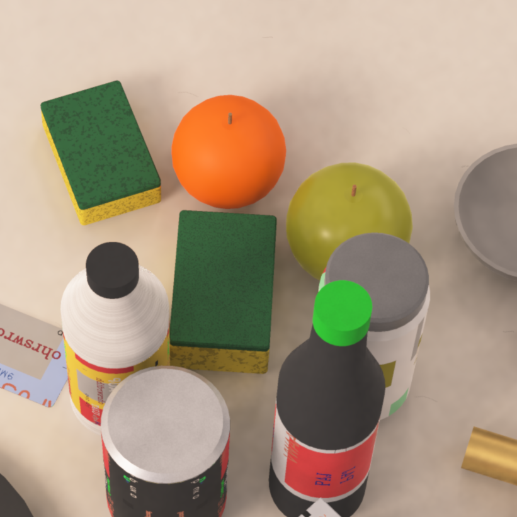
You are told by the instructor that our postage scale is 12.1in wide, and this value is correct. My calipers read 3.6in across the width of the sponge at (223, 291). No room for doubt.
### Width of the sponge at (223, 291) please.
3.6in.

